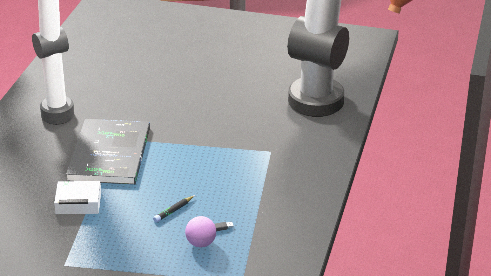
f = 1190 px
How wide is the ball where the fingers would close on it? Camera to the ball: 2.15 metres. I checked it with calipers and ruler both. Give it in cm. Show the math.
Distance = 215.0 cm (as stated)
Edges: (185, 231), (216, 231)
Span in the image = 216 - 185 = 31 px
Physical span = distance × span in the image / focal length = 215.0 × 31 / 1190 = 5.6 cm
